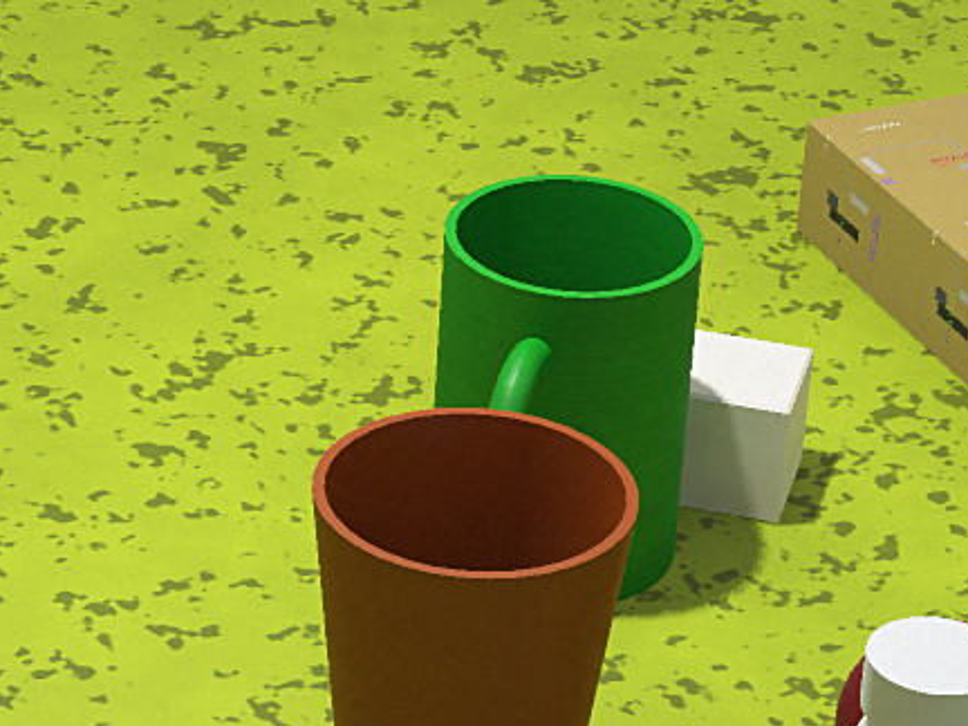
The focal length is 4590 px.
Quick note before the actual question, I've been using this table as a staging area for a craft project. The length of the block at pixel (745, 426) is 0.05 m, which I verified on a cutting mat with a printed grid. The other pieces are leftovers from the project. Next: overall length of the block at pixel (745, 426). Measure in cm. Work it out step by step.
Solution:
Real size = 5.0 cm (given)
Answer: 5.0 cm
